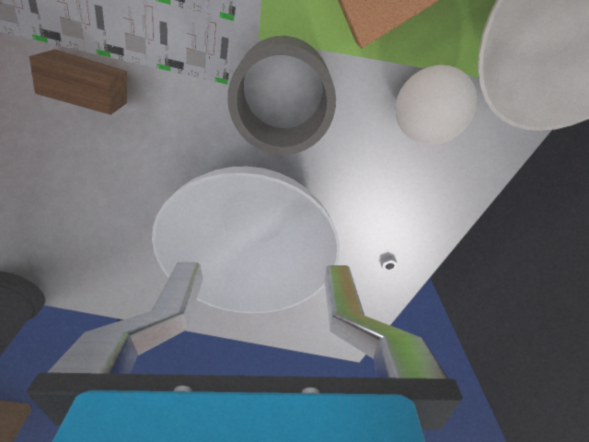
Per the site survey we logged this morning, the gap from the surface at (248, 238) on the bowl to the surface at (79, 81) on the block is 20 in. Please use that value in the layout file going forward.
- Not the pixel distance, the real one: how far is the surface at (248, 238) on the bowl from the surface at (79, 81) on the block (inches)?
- 20 in
